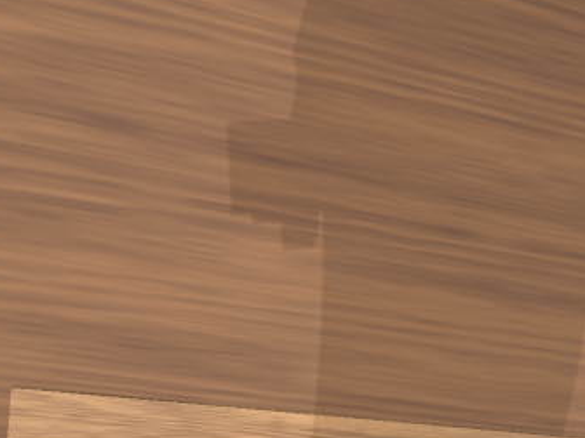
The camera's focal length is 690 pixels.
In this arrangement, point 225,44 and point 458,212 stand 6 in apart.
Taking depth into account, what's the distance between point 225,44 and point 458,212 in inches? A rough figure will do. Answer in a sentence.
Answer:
The segment joining point 225,44 and point 458,212 has a length of 6 in.
